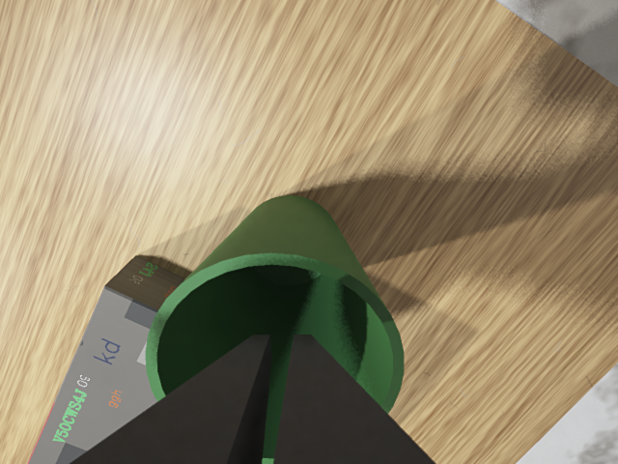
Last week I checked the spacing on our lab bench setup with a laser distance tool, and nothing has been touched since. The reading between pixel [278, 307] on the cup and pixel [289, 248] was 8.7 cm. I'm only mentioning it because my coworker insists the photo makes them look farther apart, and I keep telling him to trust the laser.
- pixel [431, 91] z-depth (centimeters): 16.8
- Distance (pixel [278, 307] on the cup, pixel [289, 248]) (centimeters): 8.7
